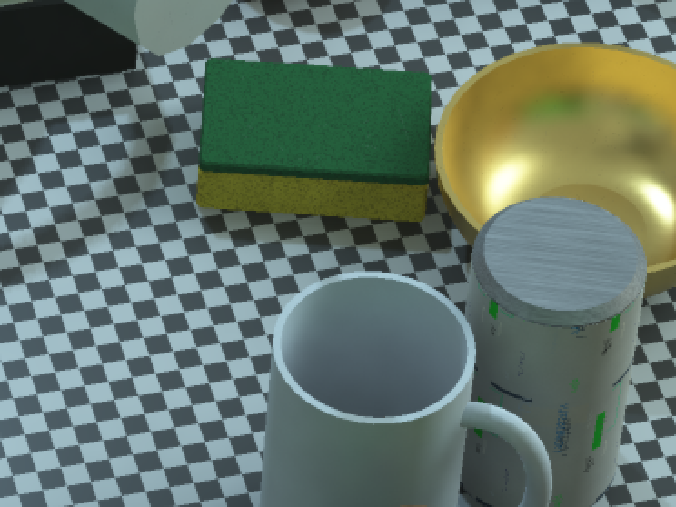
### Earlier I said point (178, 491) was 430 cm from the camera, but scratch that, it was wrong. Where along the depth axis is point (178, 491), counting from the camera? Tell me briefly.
204 cm, roughly.

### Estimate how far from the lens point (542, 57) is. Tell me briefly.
Maybe 216 cm.

